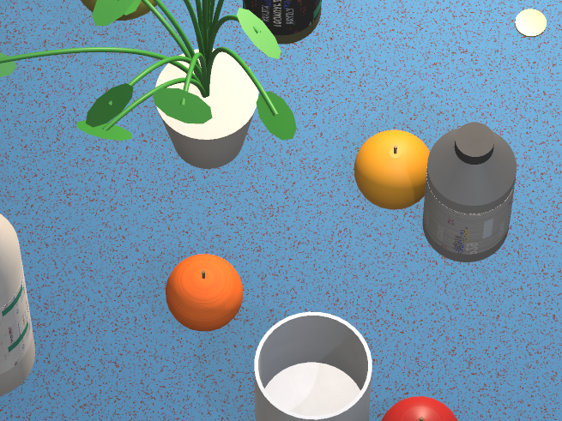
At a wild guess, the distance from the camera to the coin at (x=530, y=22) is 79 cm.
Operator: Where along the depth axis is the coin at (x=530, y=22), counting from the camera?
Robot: 284 cm
